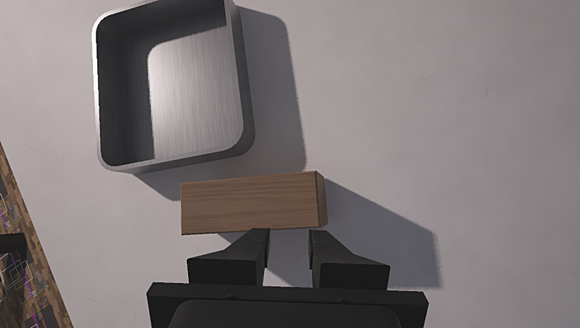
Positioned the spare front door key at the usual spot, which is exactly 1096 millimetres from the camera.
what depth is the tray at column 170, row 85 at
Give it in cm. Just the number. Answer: 35.4
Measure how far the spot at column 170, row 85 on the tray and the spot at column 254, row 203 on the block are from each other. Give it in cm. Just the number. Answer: 18.6
